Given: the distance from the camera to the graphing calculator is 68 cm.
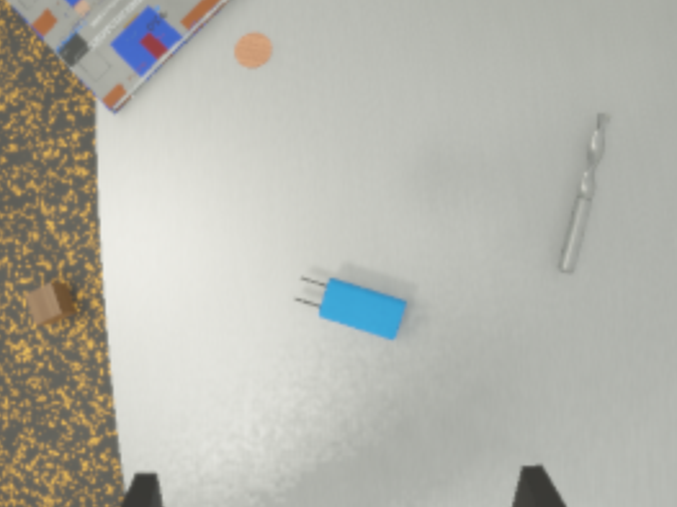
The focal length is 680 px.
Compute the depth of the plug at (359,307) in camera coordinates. Approximately 38.2 cm.
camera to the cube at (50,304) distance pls It's about 40.8 cm away.
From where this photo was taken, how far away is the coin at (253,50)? Looks like 42.6 cm.
